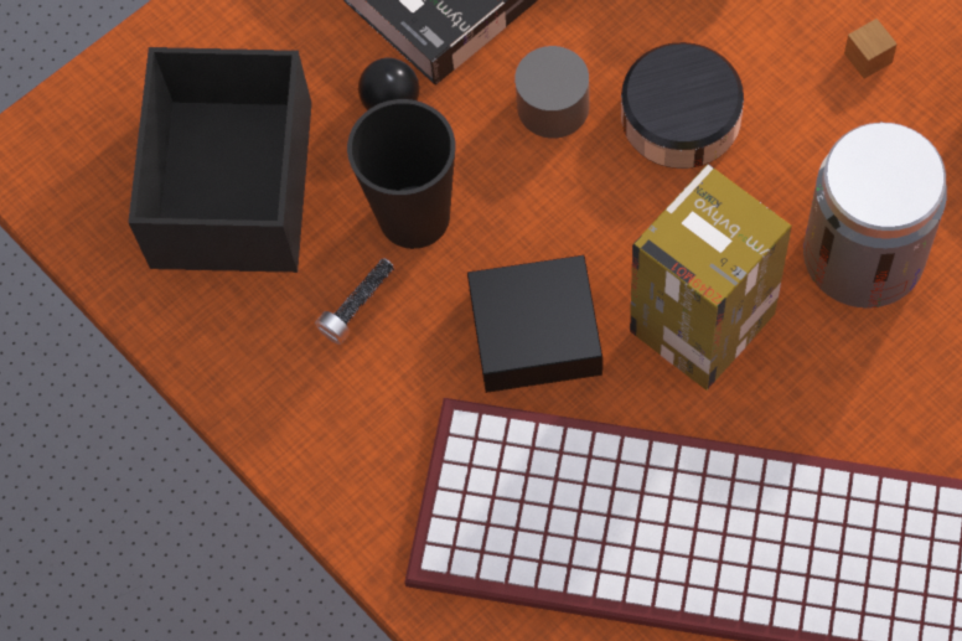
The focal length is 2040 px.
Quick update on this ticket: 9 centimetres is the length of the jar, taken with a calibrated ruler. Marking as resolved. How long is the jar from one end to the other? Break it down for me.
Real size = 9.0 cm (given)
So the length is 9.0 cm.
